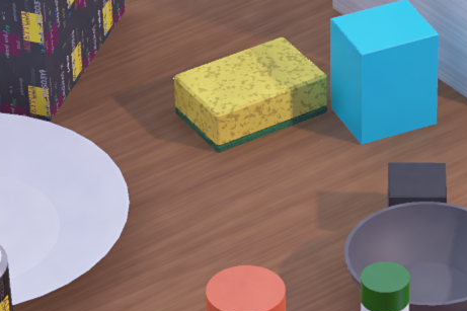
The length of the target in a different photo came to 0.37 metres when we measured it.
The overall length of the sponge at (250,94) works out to 0.11 metres.
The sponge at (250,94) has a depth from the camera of 2.13 metres.
